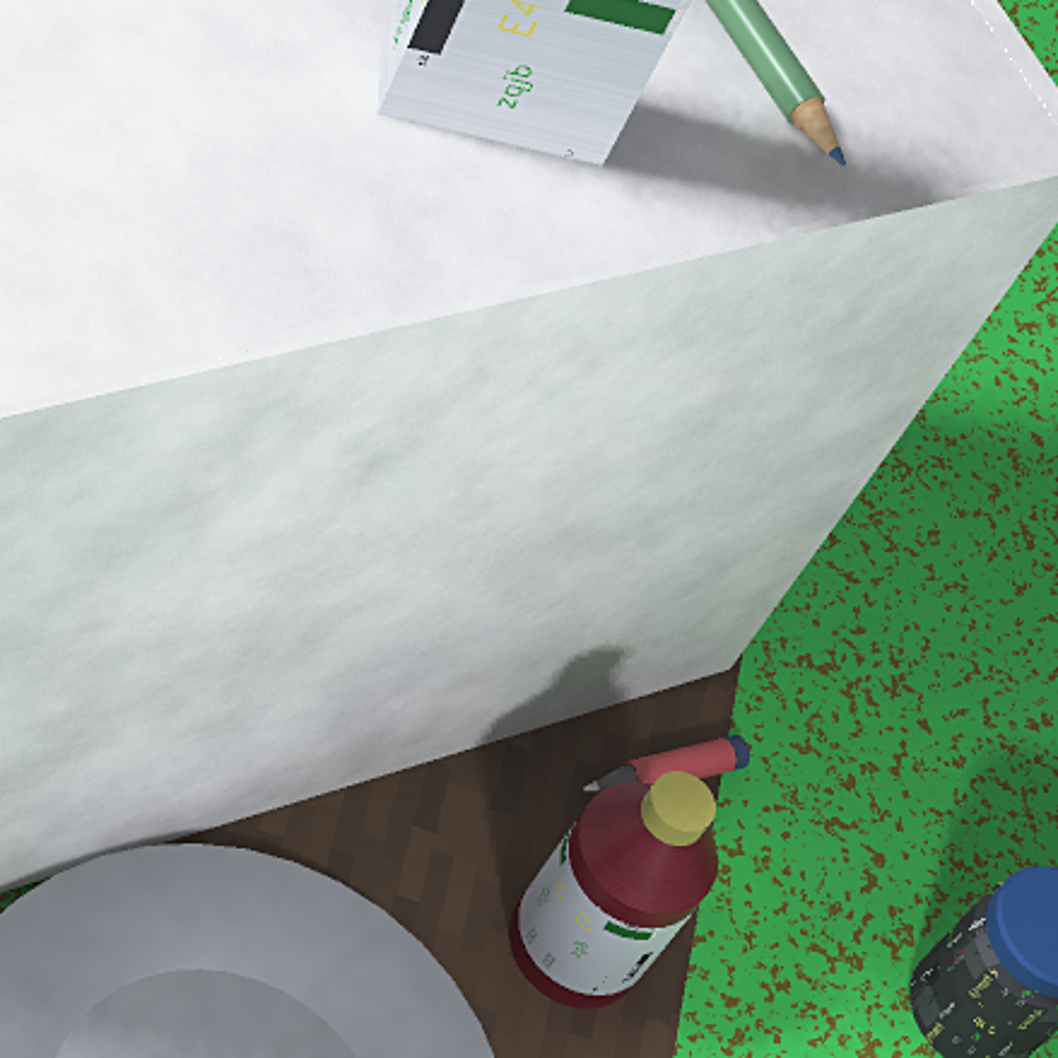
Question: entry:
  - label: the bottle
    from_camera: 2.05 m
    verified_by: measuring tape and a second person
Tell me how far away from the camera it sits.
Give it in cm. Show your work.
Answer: Depth ~ 205.0 cm (as stated)
Answer: 205.0 cm
